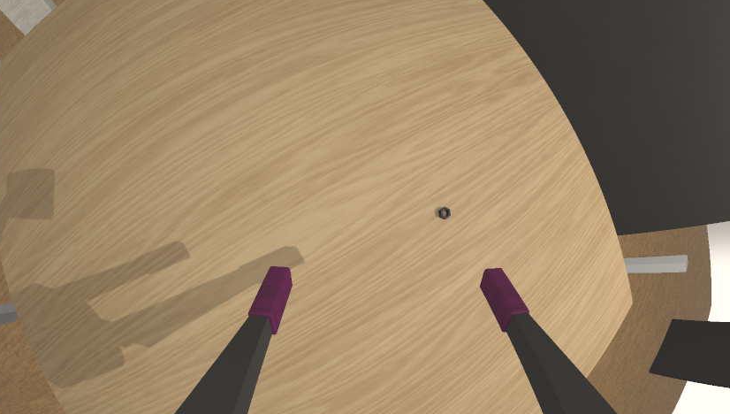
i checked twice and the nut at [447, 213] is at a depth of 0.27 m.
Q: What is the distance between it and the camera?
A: 0.27 m
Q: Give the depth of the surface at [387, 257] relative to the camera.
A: 0.254 m
